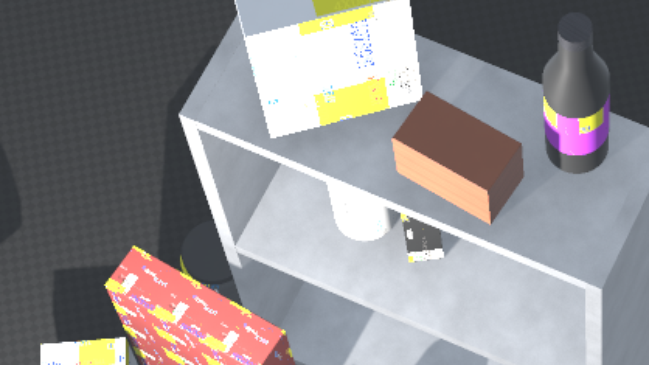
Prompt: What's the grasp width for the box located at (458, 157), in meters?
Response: 0.08

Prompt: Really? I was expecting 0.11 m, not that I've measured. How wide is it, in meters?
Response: 0.08

